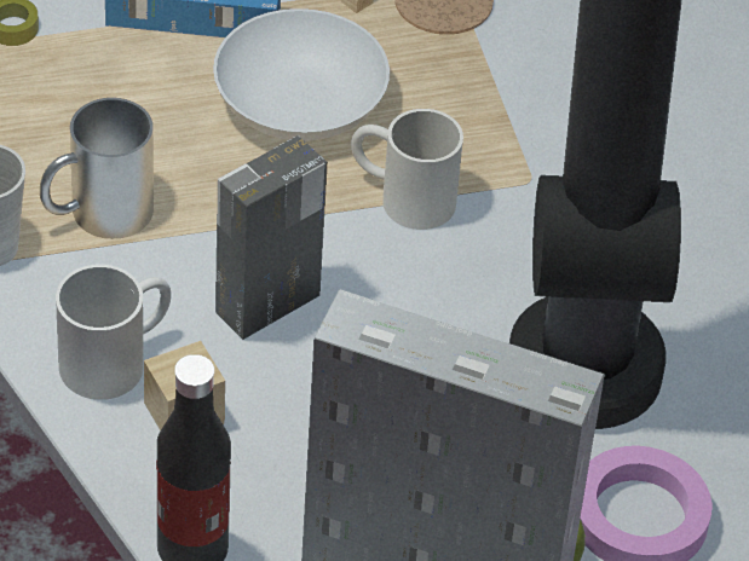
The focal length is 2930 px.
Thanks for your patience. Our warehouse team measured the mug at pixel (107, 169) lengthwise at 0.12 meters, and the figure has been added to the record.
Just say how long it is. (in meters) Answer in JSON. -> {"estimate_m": 0.12}
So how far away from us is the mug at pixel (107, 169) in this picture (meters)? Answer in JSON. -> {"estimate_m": 2.52}
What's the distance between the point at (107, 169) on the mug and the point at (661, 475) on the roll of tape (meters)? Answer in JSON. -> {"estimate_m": 0.53}
